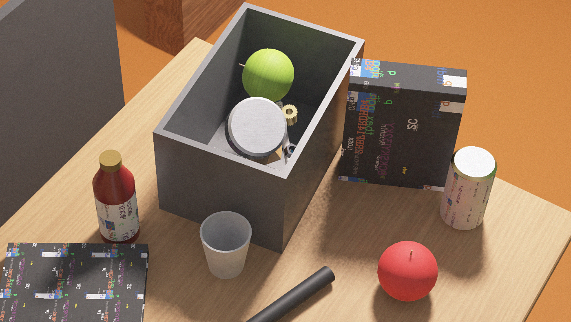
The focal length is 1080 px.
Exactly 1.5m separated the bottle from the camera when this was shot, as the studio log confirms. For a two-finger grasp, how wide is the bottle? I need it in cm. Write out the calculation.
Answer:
Depth = 150.0 cm (your figure)
Opposite edges: (94, 199), (135, 194)
Size in pixels = sqrt((135 - 94)**2 + (199 - 194)**2) = 41 px
Actual size = depth * size in pixels / focal length = 150.0 * 41 / 1080 = 5.7 cm
